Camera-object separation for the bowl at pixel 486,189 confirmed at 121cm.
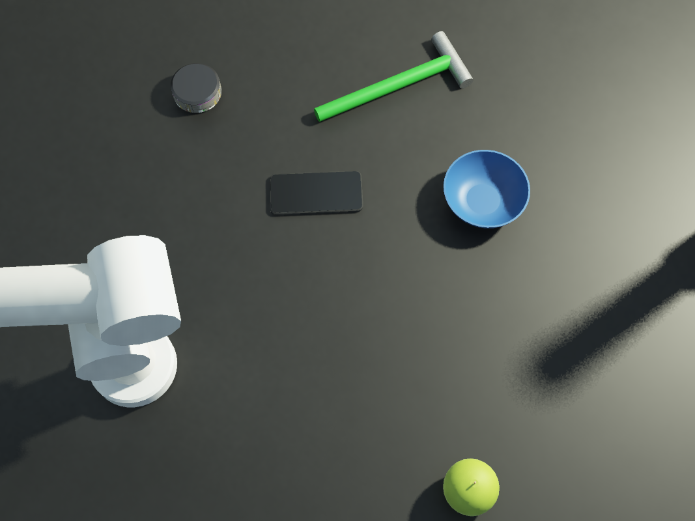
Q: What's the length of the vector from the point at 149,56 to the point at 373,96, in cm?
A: 32cm
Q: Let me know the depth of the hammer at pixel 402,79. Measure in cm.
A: 126cm
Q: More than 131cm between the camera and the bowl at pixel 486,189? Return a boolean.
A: False
